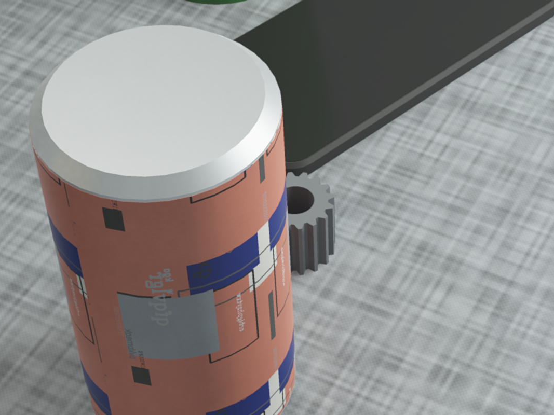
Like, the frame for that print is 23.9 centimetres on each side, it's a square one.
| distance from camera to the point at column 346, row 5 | 58.6 centimetres |
